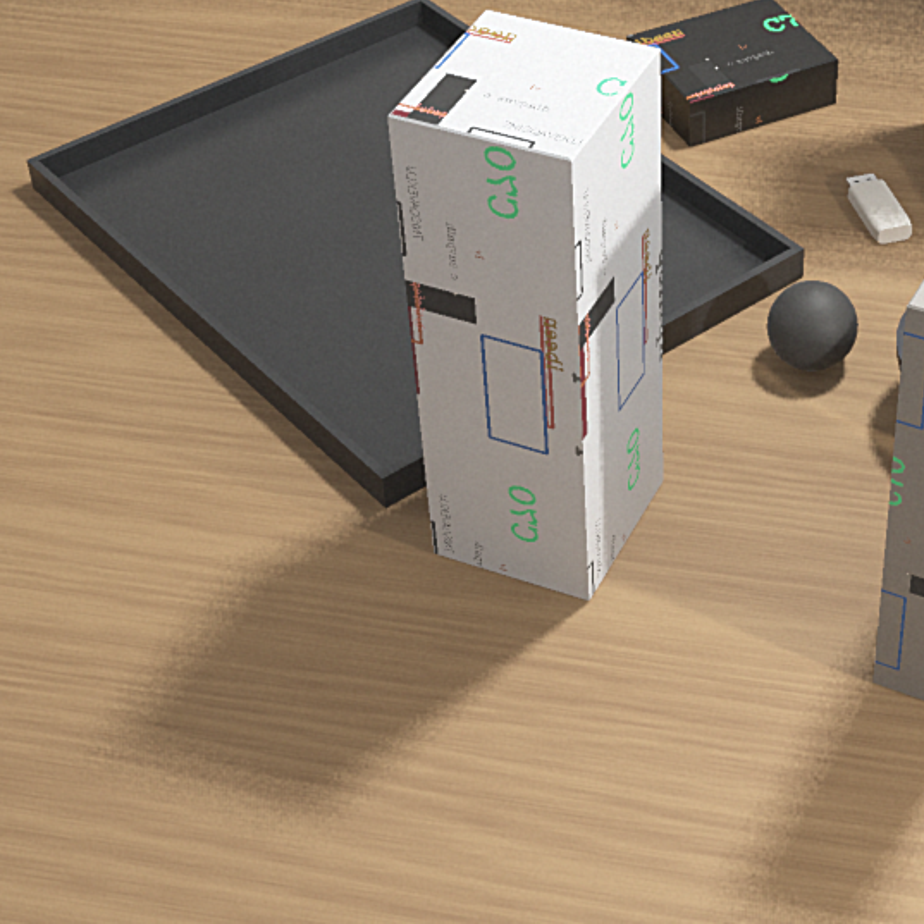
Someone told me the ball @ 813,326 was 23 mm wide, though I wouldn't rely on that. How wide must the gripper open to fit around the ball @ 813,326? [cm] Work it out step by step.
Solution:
Distance from the camera ≈ 92.8 cm
Edges: (768, 326), (857, 326)
Span in pixels = 857 − 768 = 89 px
Focal length ≈ 2150 px
Real span = distance from the camera × span in pixels ÷ focal length = 92.8 × 89 ÷ 2150 = 3.8 cm
